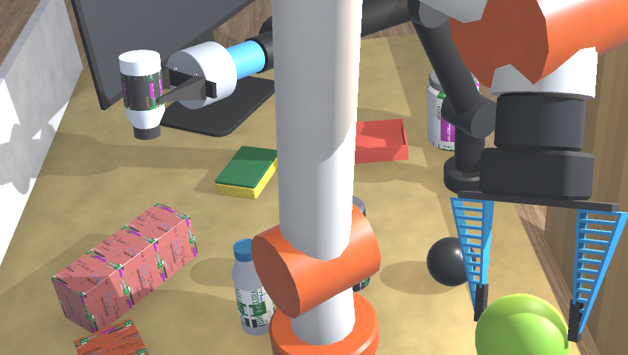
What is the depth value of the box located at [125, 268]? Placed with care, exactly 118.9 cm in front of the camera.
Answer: The depth is 118.9 cm.
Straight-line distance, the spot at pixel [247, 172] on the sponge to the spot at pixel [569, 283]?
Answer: I get 112.5 cm.
